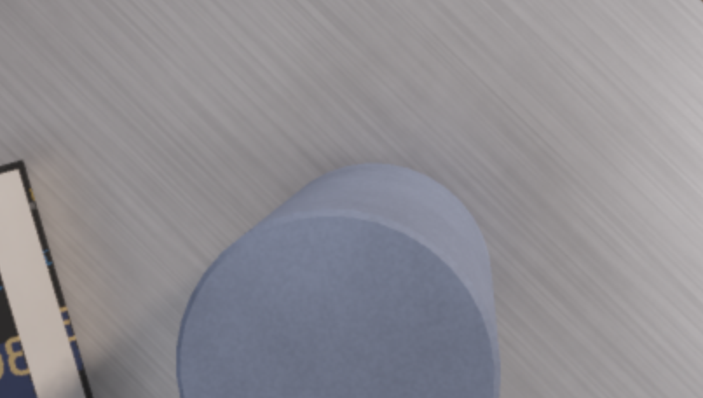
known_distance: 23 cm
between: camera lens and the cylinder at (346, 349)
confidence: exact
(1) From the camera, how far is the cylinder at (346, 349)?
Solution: 23 cm
